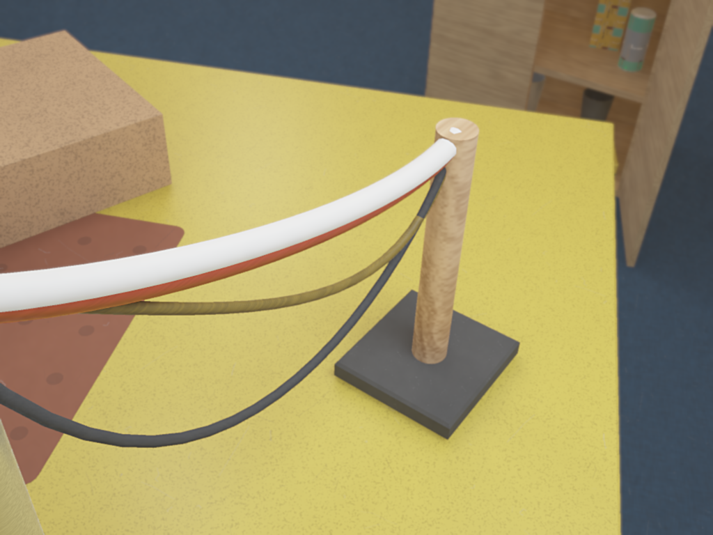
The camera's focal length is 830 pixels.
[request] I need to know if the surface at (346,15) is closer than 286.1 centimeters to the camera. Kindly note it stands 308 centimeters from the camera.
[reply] No
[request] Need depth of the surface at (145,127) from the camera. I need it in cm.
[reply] 78.2 centimeters
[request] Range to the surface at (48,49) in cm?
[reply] 87.8 centimeters
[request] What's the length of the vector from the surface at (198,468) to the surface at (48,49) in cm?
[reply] 52.1 centimeters
